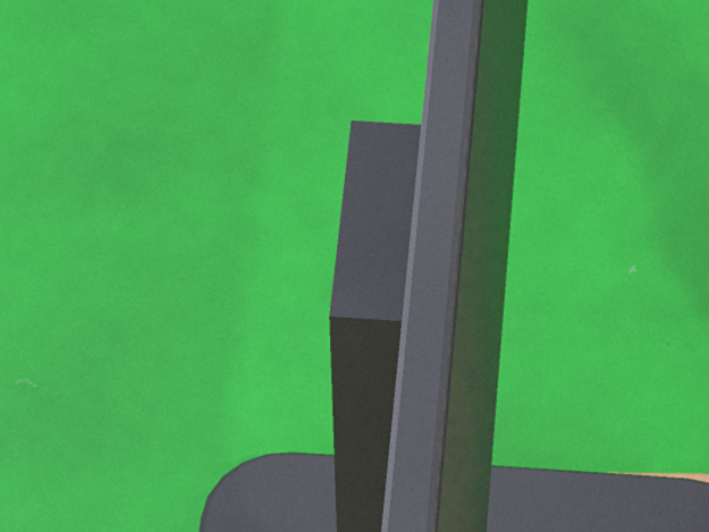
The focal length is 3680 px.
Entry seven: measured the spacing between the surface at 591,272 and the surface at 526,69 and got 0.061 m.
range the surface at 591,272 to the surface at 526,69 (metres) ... 0.061
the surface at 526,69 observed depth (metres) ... 0.876
